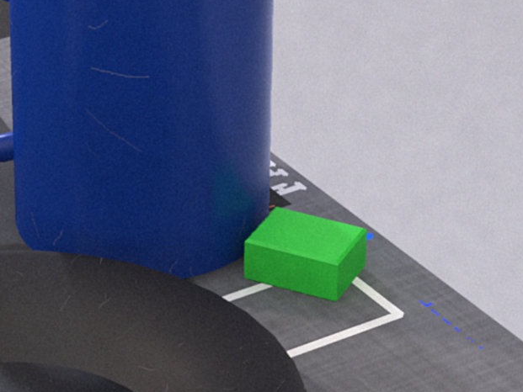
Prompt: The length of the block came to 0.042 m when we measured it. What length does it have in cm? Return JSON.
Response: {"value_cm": 4.2}

